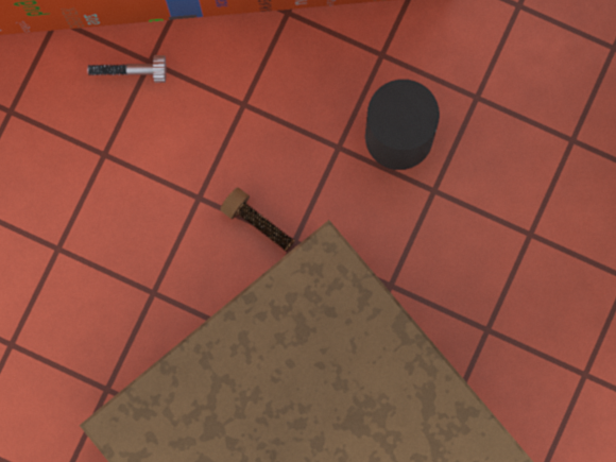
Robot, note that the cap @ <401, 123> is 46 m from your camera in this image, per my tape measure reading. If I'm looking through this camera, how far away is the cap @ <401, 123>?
It looks closer to 45.6 cm, so I'd double-check that 46 m.
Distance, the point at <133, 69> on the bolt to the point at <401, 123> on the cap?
7.4 cm
